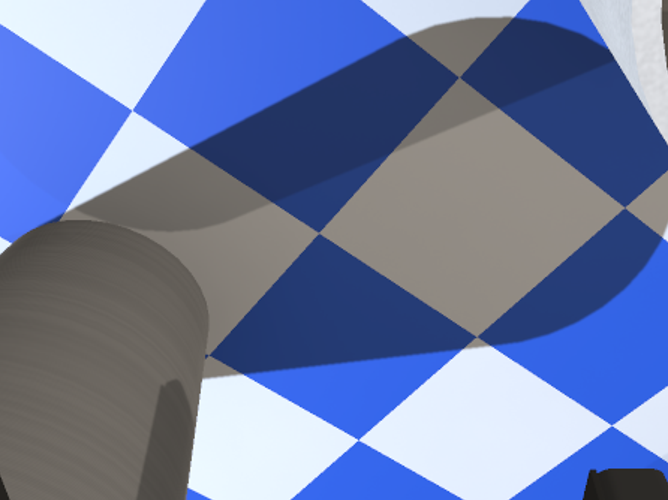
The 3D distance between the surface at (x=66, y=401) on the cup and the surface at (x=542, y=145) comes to 11.8 cm.
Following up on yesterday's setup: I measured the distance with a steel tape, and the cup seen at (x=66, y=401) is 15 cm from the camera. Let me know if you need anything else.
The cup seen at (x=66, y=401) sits 15 cm from the camera.
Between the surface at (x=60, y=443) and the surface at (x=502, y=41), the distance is 12.1 cm.
